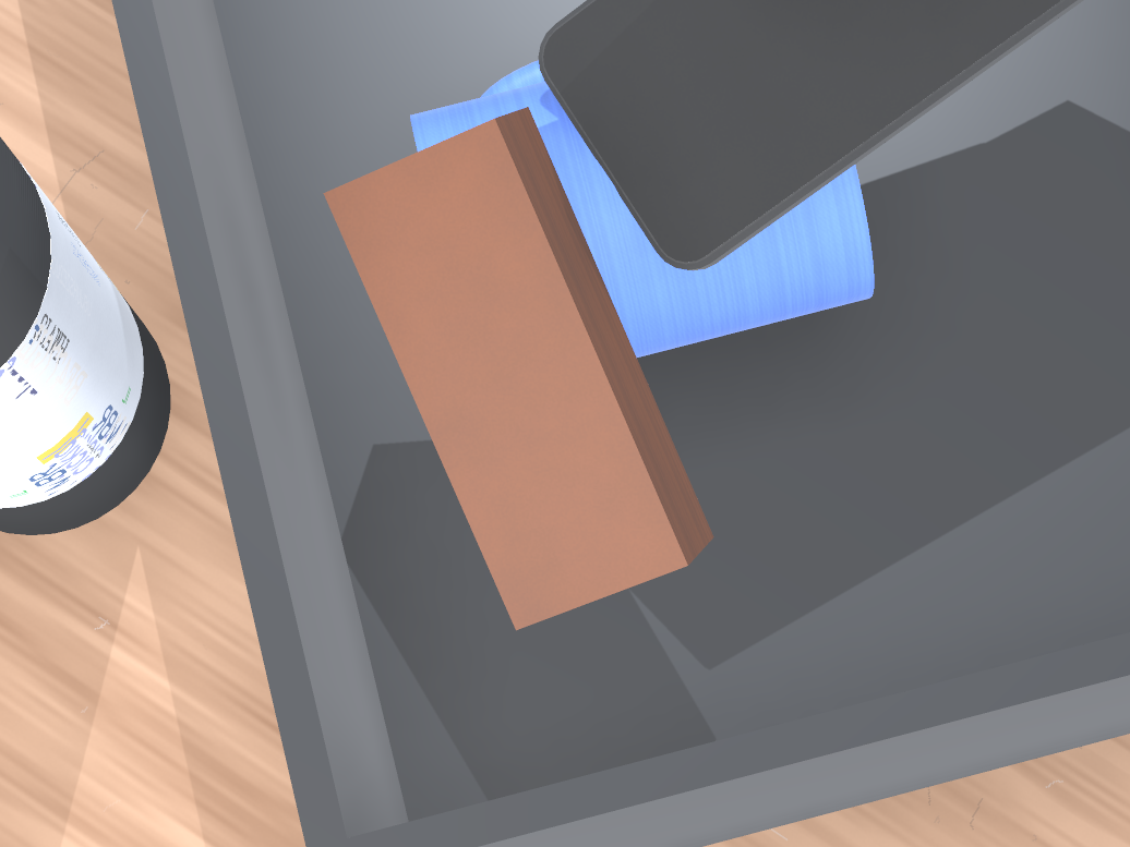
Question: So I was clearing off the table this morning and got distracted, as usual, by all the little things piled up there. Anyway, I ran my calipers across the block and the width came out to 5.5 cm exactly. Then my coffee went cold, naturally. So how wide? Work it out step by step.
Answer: Real size ~ 5.5 cm (as stated)
Answer: 5.5 cm
